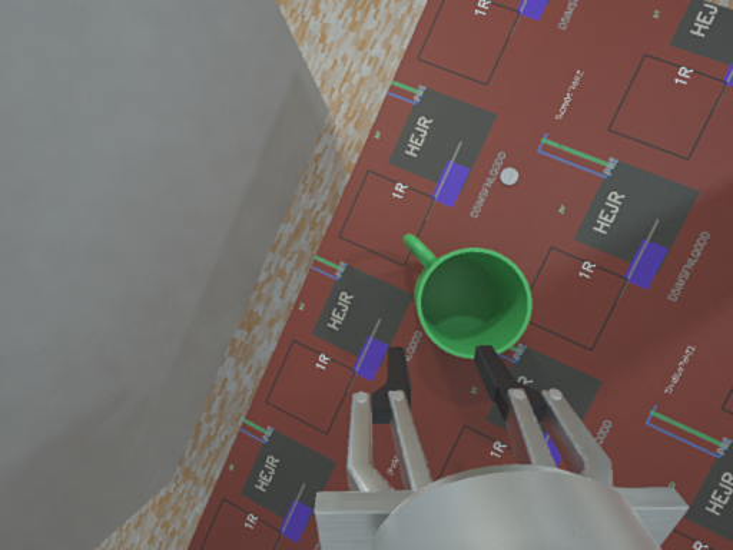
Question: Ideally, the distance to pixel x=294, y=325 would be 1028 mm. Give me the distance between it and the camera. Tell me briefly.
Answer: Close to 374 mm.

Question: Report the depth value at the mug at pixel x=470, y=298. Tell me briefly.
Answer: Maybe 345 mm.

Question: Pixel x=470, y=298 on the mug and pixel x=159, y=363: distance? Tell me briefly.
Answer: The distance is about 780 mm.

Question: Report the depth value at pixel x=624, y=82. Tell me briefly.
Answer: I'd say 327 mm.

